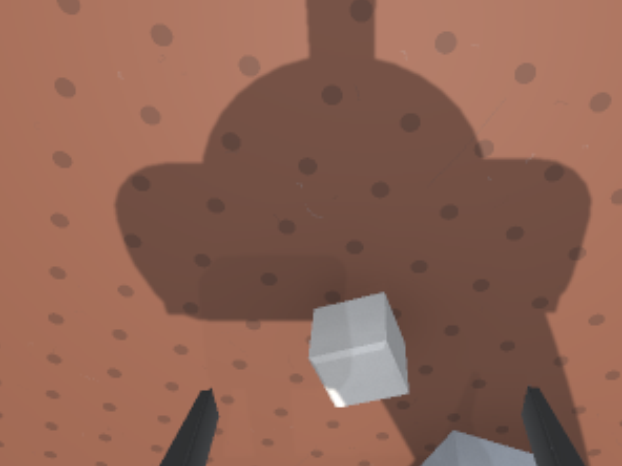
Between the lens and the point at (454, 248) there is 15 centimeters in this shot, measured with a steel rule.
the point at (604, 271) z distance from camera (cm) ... 15
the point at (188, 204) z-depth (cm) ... 15
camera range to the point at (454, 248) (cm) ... 15
